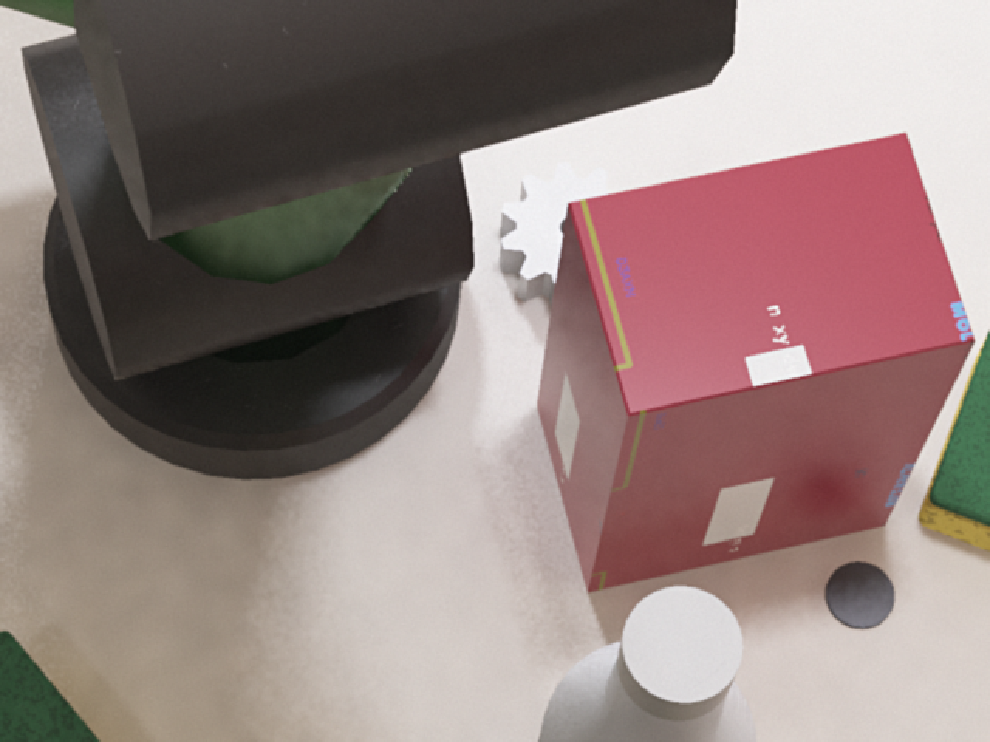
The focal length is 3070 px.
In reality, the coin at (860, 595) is 2 centimetres wide.
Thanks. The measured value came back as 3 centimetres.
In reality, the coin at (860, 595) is 3 centimetres wide.
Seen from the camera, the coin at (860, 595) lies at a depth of 132 centimetres.
